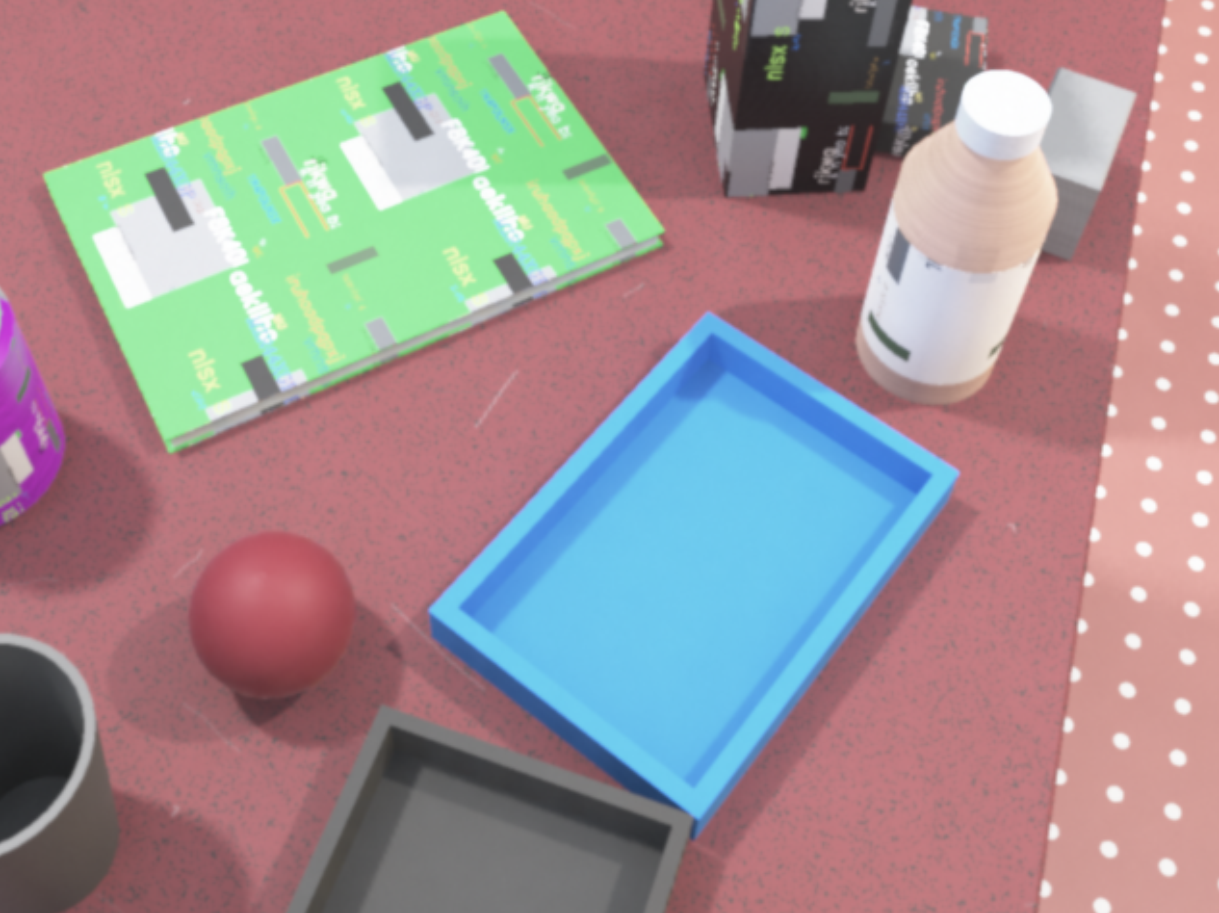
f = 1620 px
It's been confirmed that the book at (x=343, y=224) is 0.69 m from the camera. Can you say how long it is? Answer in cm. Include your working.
Depth: about 69.0 cm (as stated)
Opposite edges: (106, 314), (577, 115)
Apparent span = sqrt((577 - 106)^2 + (314 - 115)^2) = 511 px
Real span = depth * apparent span / focal length = 69.0 * 511 / 1620 = 21.8 cm
